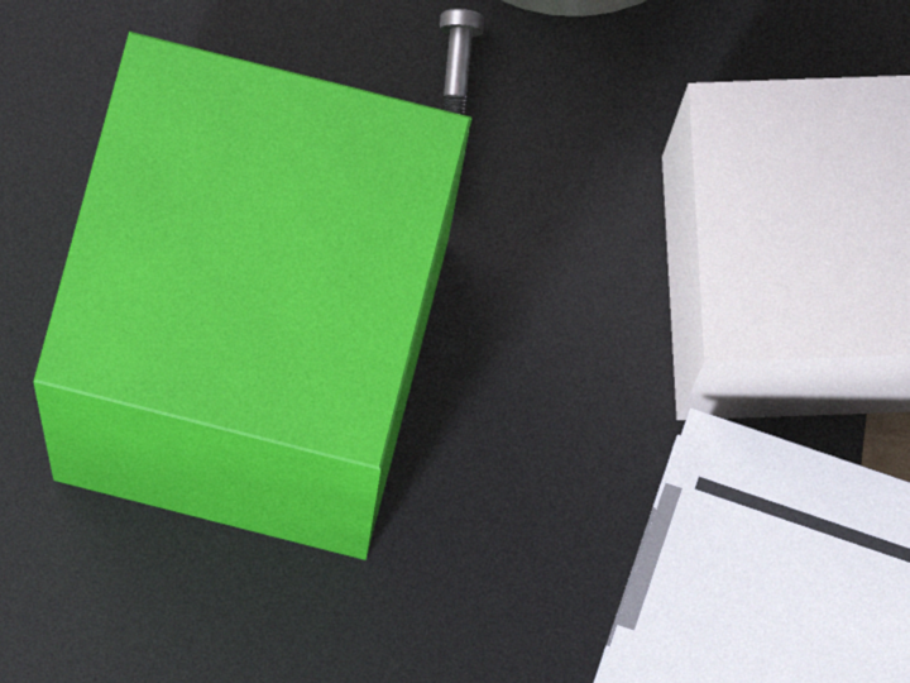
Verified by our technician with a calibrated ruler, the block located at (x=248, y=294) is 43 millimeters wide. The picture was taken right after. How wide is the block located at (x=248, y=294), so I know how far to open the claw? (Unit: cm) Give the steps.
Physical size ≈ 4.3 cm (your figure)
Answer: 4.3 cm
